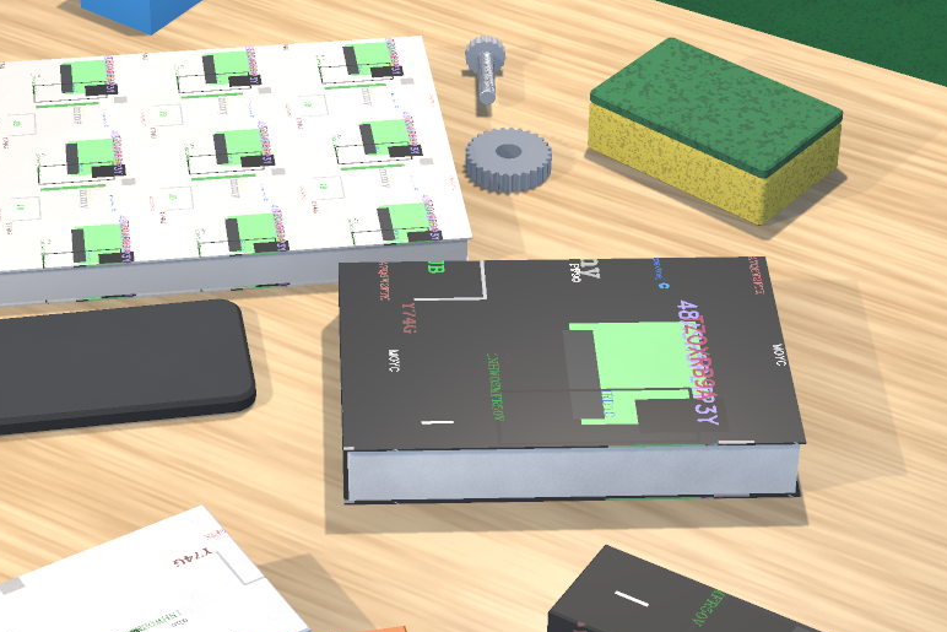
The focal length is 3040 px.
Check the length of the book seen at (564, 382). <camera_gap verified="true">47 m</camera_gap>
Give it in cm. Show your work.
47 m can't be right, so I'll go by the picture.
Distance: about 121.3 cm
Endpoints: (341, 383), (791, 376)
Size in the image = sqrt((791 - 341)^2 + (383 - 376)^2) = 450 px
Actual size = distance * size in the image / focal length = 121.3 * 450 / 3040 = 18.0 cm
